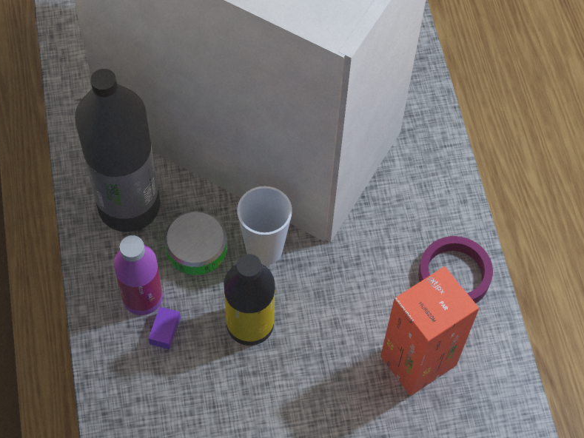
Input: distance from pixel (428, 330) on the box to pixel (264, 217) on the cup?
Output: 0.3 m.
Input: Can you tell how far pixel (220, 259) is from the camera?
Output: 1.6 m.
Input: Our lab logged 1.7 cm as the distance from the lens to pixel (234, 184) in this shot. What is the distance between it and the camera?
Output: It looks closer to 1.7 m, so I'd double-check that 1.7 cm.
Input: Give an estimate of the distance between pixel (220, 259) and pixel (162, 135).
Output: 0.2 m.
